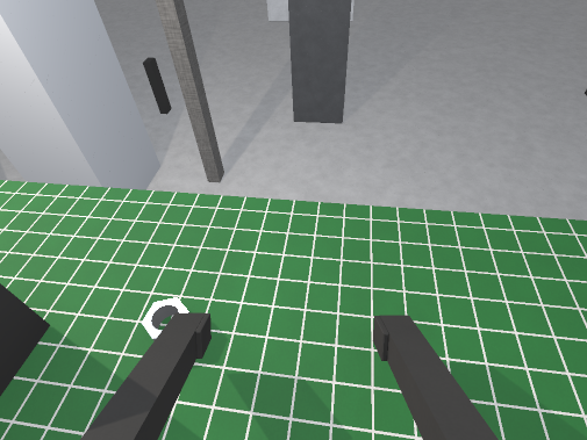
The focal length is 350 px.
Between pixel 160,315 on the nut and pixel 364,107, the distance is 205 cm.
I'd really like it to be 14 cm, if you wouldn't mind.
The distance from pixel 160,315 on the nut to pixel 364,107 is 205 cm.
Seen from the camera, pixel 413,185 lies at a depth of 156 cm.
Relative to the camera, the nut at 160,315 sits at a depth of 17 cm.
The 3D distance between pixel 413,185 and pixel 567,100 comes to 124 cm.
